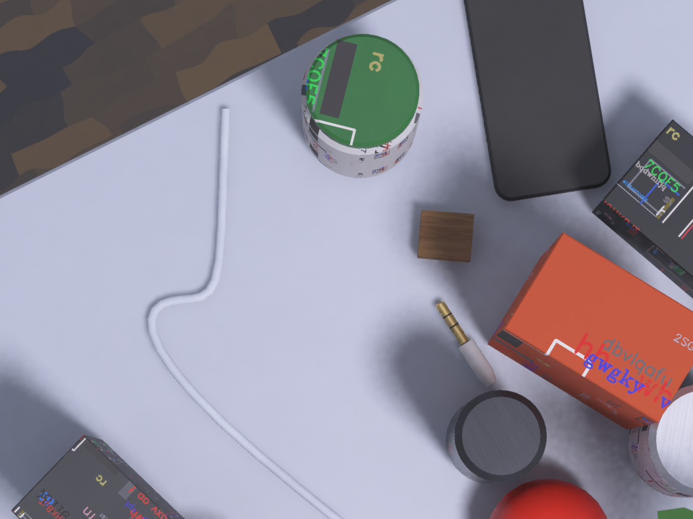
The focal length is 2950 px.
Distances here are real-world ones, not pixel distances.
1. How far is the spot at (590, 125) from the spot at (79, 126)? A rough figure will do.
About 0.9 m.
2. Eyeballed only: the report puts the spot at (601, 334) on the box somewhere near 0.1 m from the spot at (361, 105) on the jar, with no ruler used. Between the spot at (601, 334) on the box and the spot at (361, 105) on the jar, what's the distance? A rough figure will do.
About 0.2 m.
